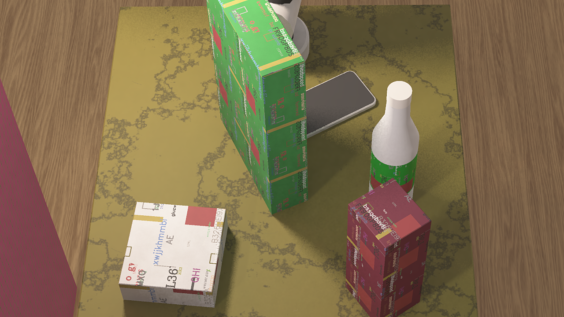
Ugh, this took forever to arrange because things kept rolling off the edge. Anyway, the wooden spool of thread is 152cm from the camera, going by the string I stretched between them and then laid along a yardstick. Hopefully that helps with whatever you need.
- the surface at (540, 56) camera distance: 290cm
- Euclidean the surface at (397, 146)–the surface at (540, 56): 159cm
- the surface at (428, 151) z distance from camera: 159cm
